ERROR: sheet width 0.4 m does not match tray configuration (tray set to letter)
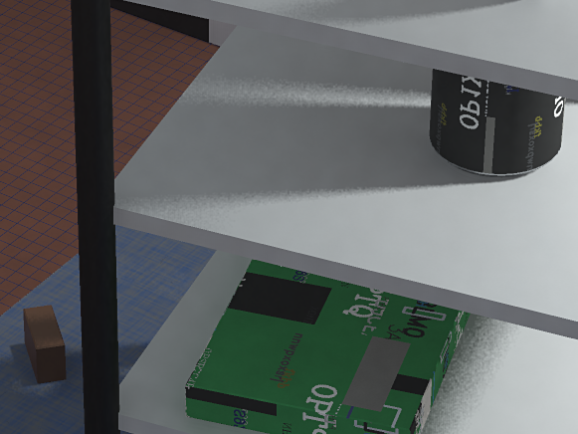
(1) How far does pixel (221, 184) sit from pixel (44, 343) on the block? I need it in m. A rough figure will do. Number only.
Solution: 0.4
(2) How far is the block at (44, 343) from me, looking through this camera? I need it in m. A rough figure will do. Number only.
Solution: 1.9
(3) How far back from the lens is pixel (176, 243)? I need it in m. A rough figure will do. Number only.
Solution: 2.1
